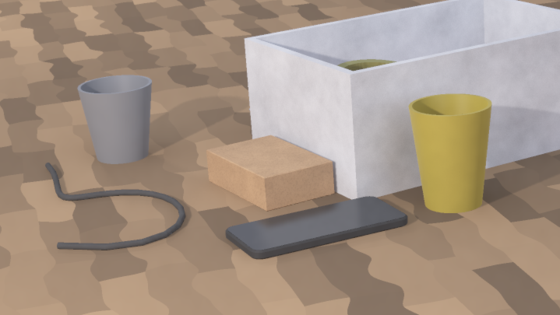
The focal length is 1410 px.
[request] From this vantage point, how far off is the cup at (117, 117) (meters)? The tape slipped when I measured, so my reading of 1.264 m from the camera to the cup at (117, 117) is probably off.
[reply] 1.418 m
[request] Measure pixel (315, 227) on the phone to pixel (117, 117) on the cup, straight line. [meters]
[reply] 0.309 m
